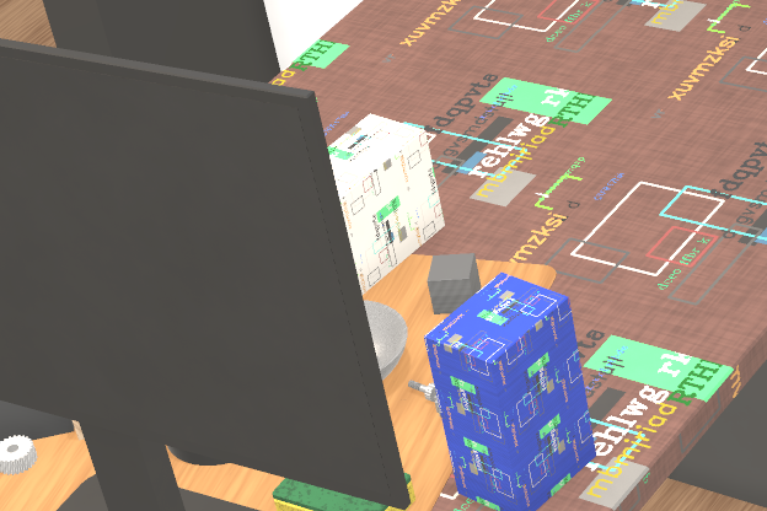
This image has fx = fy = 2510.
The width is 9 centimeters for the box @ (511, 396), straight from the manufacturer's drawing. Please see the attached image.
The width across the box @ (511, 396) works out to 9 centimeters.
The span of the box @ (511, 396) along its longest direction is 14 centimeters.
